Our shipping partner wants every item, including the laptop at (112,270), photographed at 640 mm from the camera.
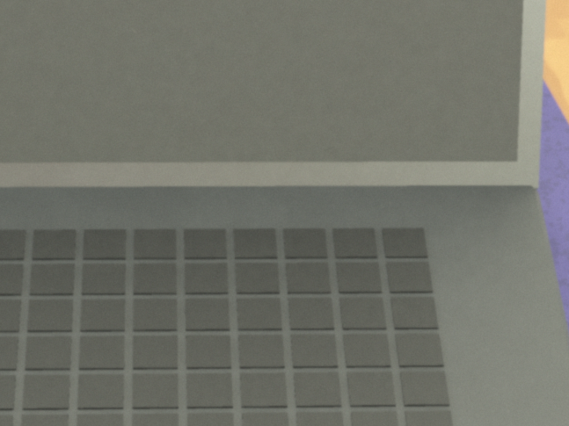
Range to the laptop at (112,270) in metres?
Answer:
0.737 m
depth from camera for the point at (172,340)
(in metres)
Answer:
0.711 m
